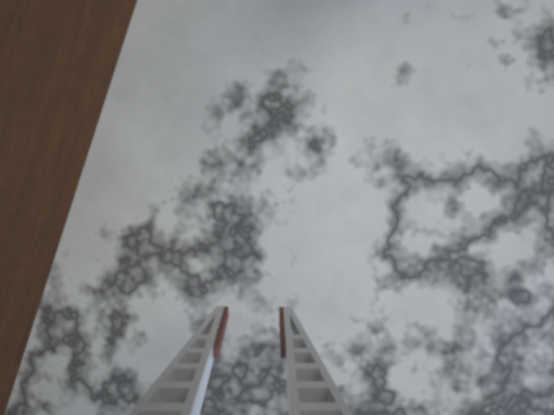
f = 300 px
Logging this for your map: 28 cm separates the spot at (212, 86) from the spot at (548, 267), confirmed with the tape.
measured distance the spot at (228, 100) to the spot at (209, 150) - 4.1 cm
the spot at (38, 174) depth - 109.5 cm
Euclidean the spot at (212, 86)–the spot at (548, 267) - 28 cm
